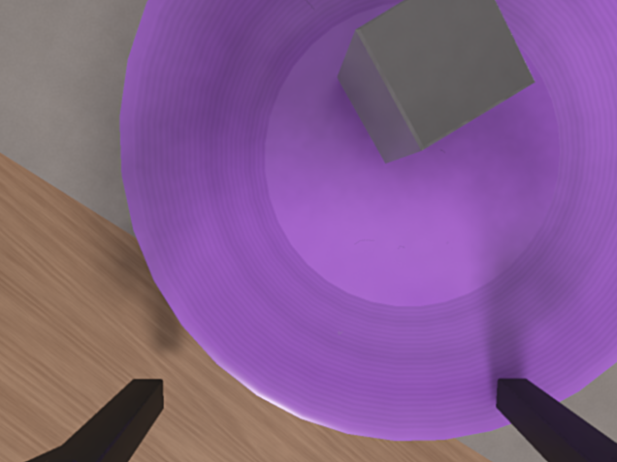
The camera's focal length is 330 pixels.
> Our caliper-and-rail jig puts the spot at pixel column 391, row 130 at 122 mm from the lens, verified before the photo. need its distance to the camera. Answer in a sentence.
The depth is 122 mm.
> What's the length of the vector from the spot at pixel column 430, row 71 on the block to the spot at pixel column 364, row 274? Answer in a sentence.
It comes to 88 mm.
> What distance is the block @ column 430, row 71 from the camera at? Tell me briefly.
105 mm from the camera.
